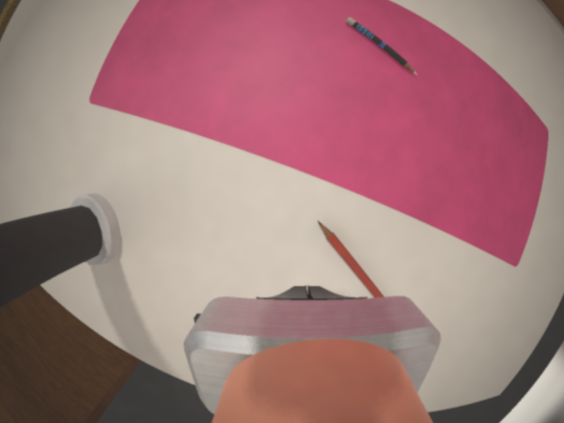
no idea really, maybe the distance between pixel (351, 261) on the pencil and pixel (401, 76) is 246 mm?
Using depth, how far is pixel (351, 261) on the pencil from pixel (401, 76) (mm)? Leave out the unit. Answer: 199
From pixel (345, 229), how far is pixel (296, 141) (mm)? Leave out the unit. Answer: 96
